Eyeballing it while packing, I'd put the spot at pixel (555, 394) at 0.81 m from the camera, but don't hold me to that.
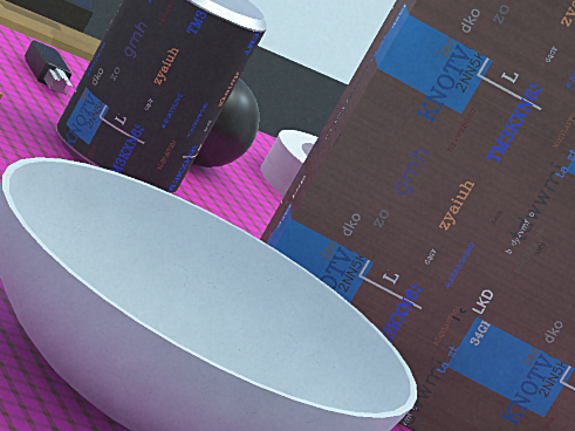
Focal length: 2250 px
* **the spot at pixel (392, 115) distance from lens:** 1.029 m
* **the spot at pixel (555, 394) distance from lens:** 1.067 m
